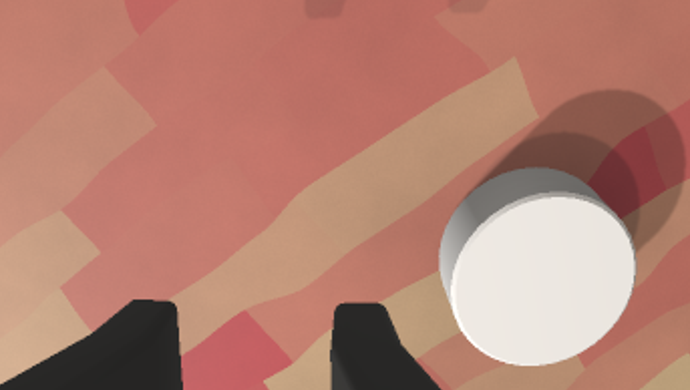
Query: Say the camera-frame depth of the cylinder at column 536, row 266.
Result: 23.6 centimetres
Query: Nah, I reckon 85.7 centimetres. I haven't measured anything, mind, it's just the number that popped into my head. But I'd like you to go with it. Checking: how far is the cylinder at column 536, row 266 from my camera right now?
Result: 23.6 centimetres
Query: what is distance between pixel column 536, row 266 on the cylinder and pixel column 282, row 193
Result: 8.3 centimetres
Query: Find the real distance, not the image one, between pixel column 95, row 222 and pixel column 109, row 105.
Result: 4 centimetres
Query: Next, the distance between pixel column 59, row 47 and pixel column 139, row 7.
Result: 2.9 centimetres
